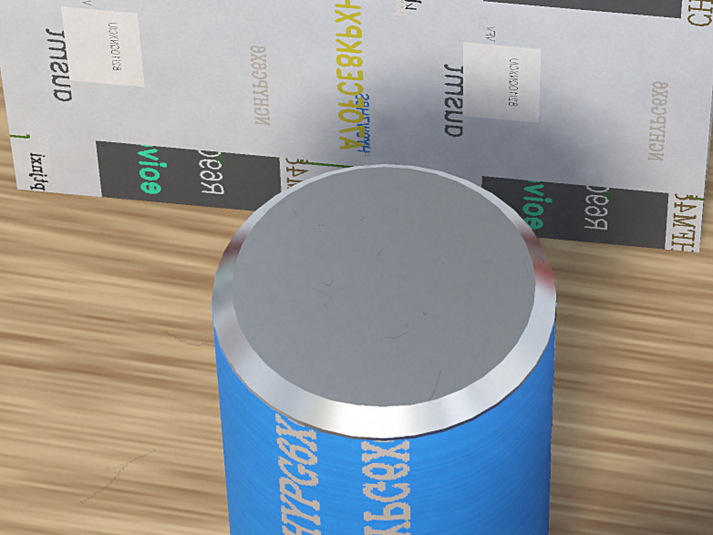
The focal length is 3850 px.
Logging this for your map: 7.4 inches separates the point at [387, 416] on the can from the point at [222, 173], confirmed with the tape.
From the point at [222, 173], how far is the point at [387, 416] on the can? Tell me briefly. 7.4 inches
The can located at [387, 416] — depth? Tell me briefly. That's 28.2 inches.
